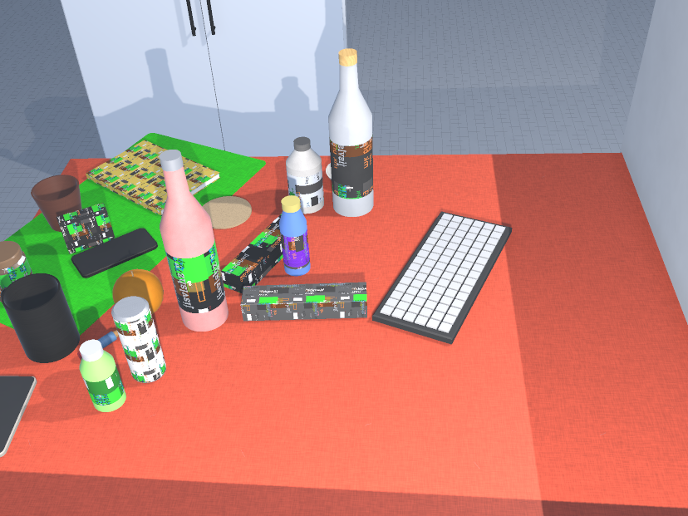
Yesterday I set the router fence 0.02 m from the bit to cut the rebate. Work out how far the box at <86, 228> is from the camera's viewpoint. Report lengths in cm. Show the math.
Real span ≈ 8.4 cm
Opposite edges: (63, 235), (108, 221)
Apparent span = √((108 - 63)² + (235 - 221)²) = 47 px
Focal length ≈ 750 px
Distance from the camera = focal length × real span / apparent span = 750 × 8.4 / 47 = 134.0 cm
